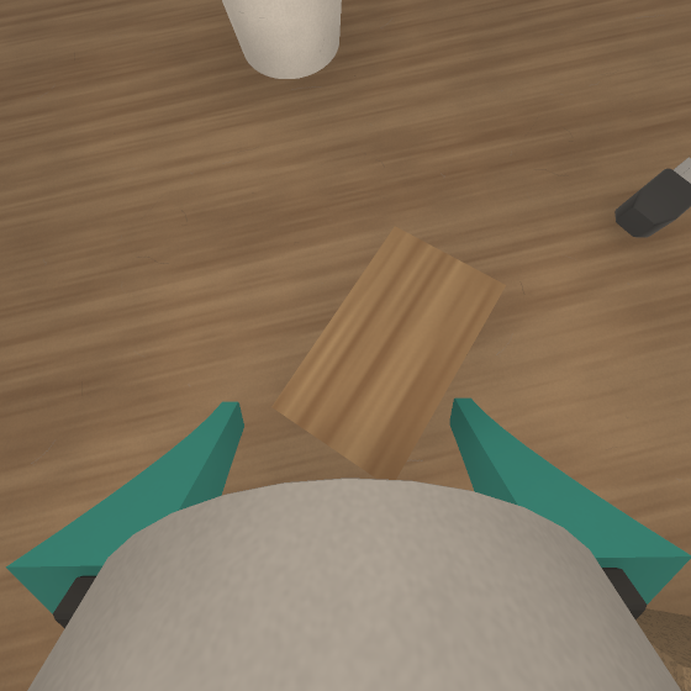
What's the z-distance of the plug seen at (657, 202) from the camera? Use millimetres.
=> 115 millimetres
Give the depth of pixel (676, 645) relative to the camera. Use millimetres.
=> 78 millimetres
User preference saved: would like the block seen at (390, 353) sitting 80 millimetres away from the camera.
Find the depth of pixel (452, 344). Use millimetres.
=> 85 millimetres
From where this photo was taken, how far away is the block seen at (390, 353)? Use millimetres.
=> 85 millimetres
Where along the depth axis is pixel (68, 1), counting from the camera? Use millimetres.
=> 171 millimetres
